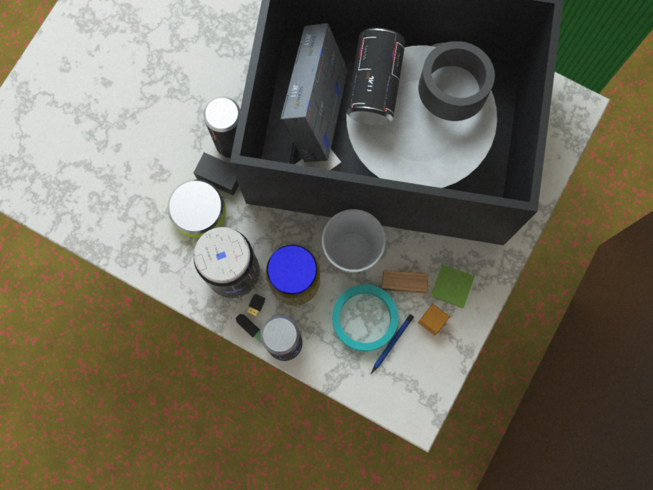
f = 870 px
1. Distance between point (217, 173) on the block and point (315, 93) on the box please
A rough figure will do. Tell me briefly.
Roughly 0.2 meters in a straight line.
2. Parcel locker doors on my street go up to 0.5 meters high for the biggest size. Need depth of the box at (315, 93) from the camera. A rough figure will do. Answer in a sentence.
The box at (315, 93) sits about 1.2 meters away.
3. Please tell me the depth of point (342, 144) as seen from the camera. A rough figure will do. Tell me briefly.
Depth: 1.4 meters.
